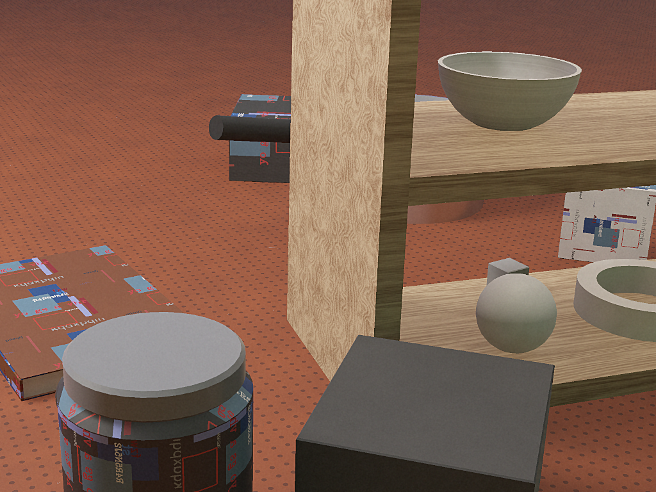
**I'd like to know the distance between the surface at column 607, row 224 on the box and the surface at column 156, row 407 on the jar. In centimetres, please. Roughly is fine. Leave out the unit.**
61

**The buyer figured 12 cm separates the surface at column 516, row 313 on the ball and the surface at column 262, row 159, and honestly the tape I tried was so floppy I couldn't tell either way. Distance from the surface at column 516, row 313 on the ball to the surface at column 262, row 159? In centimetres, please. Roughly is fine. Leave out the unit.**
50

